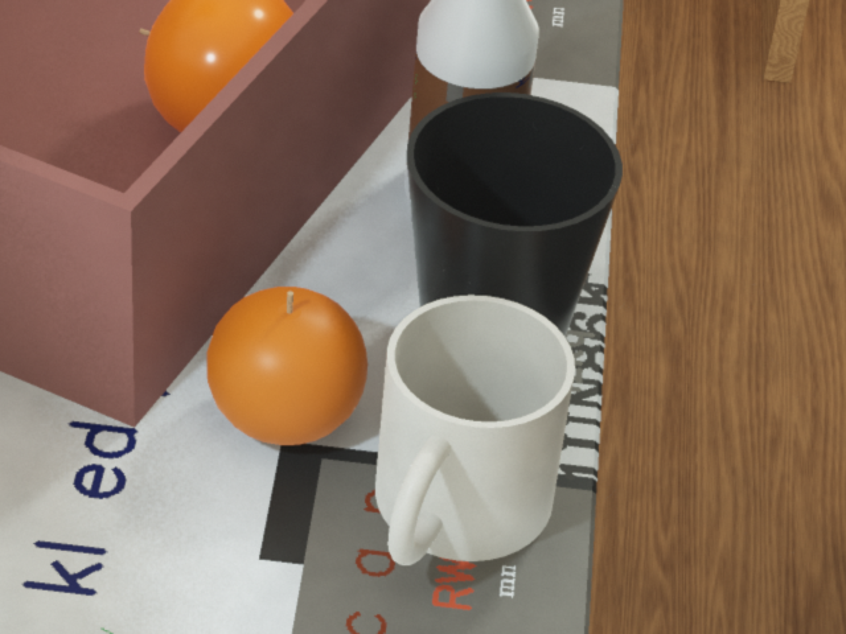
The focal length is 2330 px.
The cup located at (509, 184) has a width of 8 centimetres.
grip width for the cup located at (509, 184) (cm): 8
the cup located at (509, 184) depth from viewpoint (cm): 101
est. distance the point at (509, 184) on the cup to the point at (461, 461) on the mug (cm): 17
